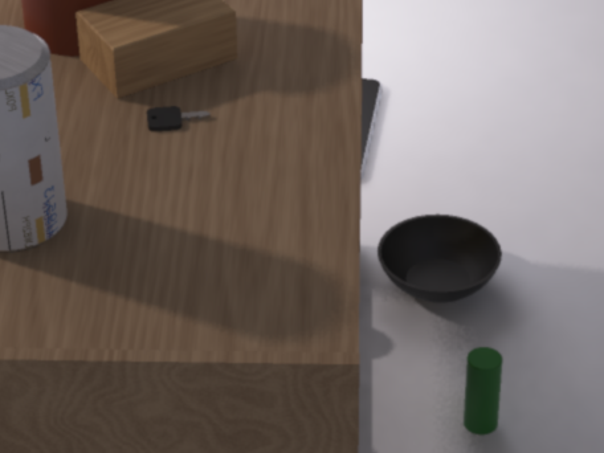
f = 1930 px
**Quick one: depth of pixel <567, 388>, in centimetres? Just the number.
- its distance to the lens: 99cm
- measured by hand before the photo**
99

